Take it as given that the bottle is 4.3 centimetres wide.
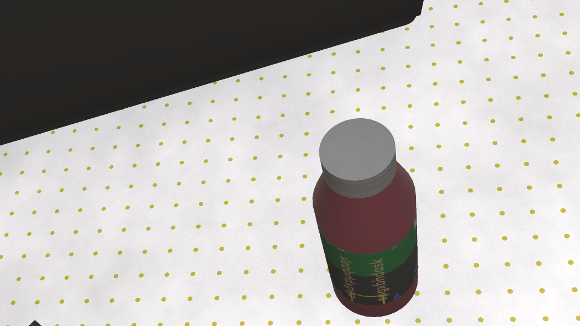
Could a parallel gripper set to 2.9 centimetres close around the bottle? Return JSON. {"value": false}
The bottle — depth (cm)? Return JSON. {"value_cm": 31.7}
